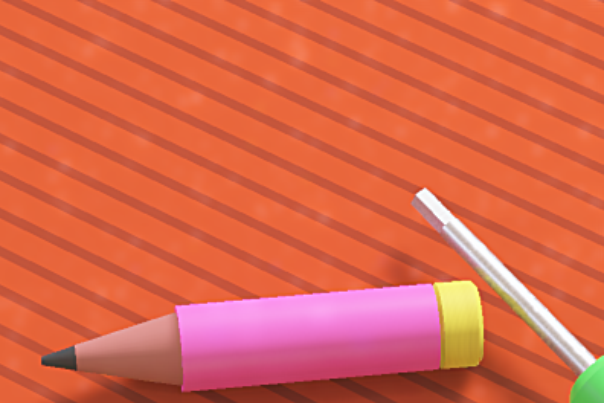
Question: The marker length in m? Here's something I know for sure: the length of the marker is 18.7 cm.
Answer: 0.187

